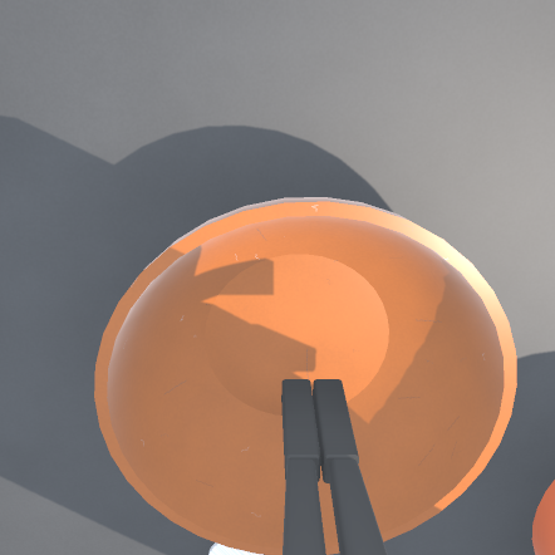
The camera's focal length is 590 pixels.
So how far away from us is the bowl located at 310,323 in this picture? 16.9cm
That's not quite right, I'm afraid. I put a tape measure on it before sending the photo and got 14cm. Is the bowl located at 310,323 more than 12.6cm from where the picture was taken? yes
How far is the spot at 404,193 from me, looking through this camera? 13.2cm
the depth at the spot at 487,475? 16.4cm
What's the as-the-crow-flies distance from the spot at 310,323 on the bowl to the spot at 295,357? 1cm
